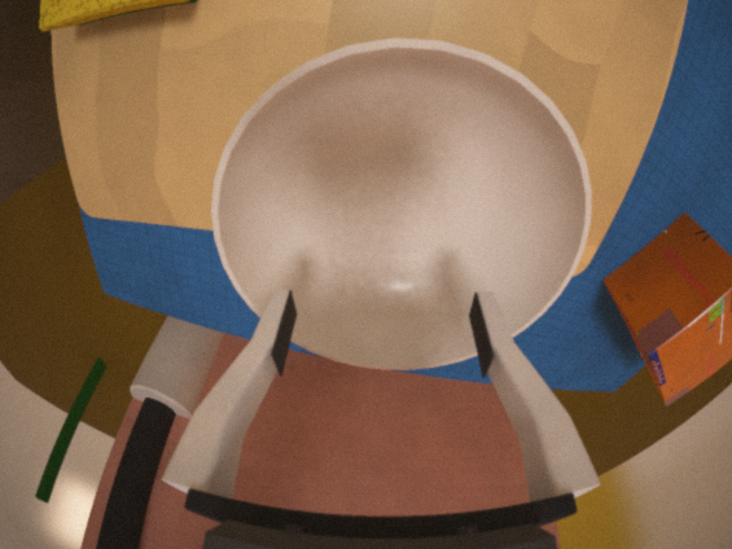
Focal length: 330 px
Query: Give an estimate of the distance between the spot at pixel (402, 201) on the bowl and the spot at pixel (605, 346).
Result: About 24.9 centimeters.
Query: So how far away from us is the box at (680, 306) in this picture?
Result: About 13.3 centimeters.
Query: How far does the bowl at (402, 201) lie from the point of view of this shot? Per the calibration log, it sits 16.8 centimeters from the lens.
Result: 16.8 centimeters.
